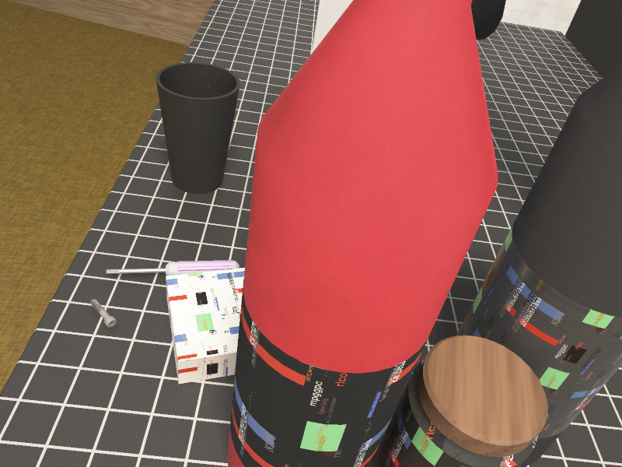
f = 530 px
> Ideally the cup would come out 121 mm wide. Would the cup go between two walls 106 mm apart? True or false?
true
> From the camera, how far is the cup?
471 mm
